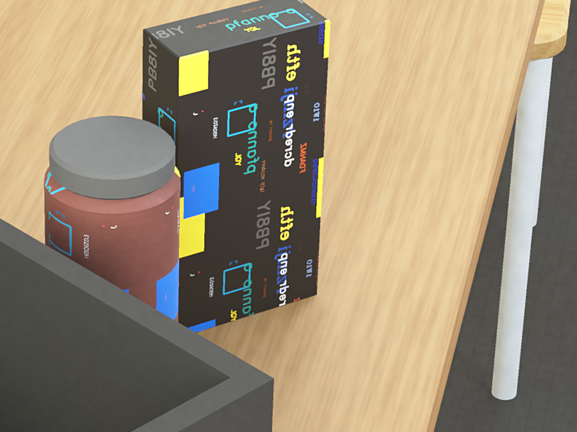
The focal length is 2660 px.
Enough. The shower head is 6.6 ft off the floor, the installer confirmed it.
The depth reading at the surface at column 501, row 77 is 5.6 ft.
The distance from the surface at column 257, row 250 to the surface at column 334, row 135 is 0.7 ft.
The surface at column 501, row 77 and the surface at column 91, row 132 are 1.4 ft apart.
